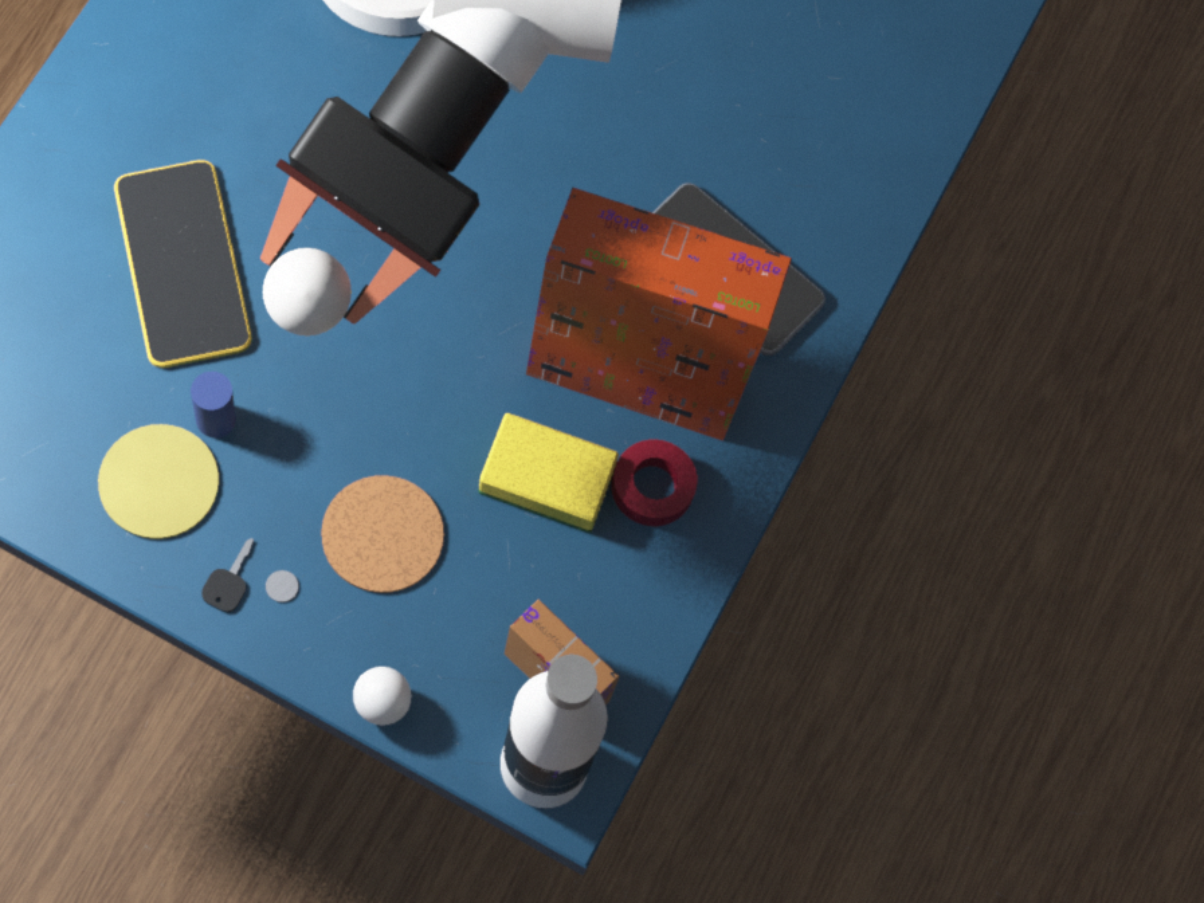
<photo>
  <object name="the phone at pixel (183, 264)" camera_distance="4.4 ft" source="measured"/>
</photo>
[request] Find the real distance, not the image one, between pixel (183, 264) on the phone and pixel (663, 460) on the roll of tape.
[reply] 1 ft
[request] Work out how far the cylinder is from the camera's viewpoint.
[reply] 4.2 ft
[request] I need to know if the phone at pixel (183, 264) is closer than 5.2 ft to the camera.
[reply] Yes
